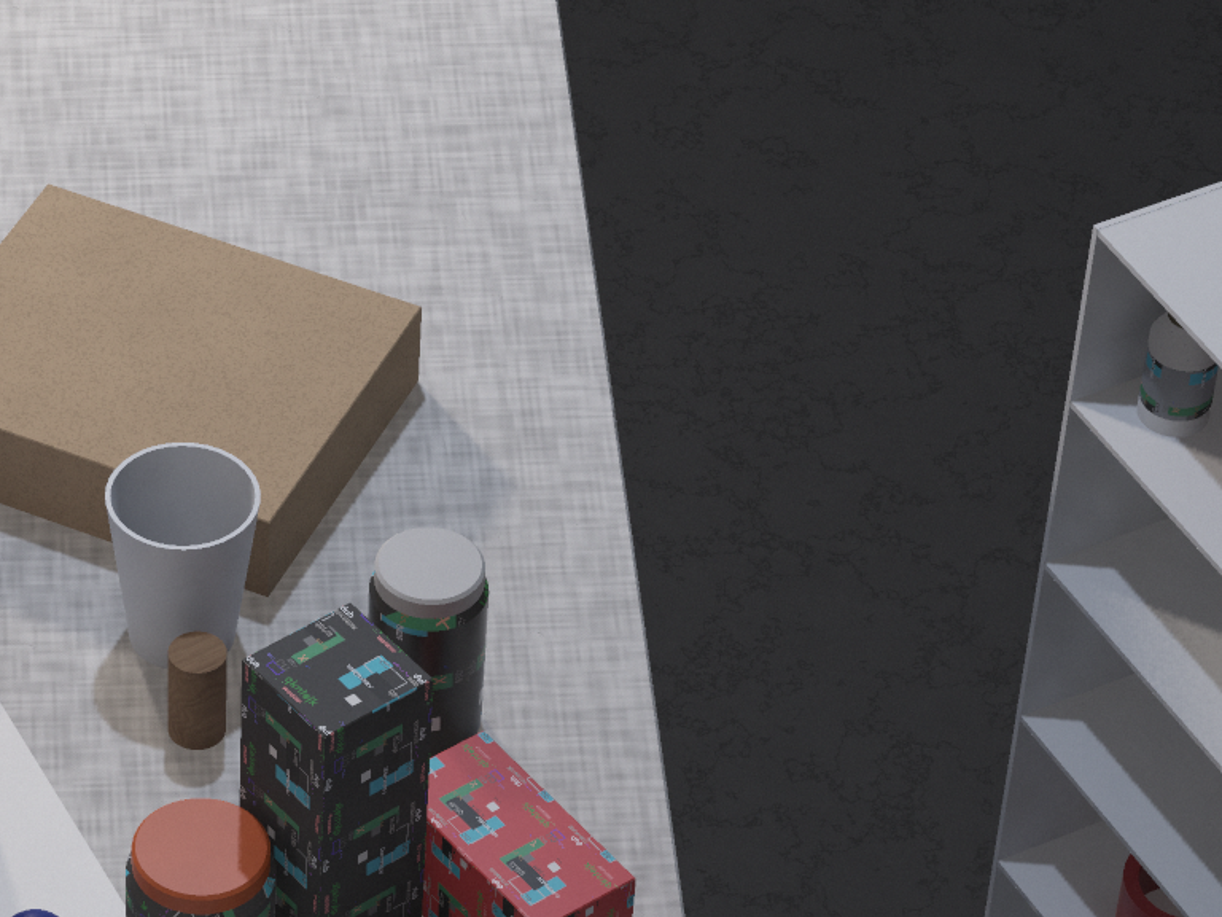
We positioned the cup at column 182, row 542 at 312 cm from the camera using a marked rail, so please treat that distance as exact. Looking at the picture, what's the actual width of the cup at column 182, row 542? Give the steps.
Distance from the camera ≈ 312.0 cm (from the question)
Edges: (116, 564), (252, 540)
Size in pixels = √((252 - 116)² + (564 - 540)²) = 138 px
Focal length ≈ 5490 px
True size = distance from the camera · size in pixels / focal length = 312.0 · 138 / 5490 = 7.8 cm
